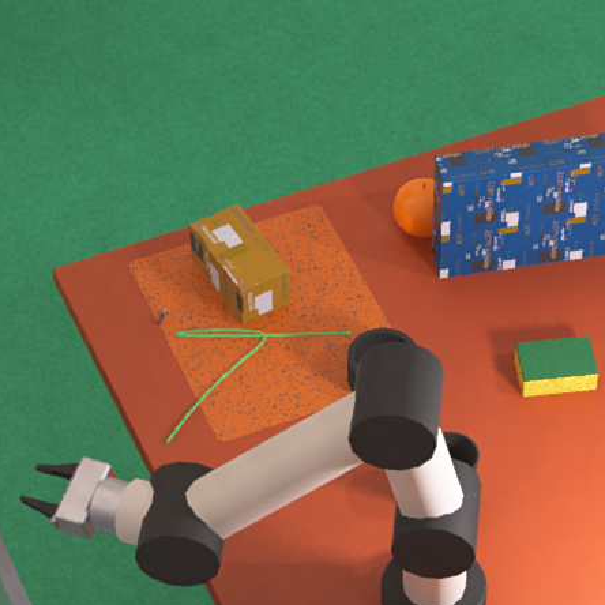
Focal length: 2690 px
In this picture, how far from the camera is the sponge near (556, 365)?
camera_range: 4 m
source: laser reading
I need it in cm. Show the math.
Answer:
Depth: about 400.0 cm (given)
Answer: 400.0 cm
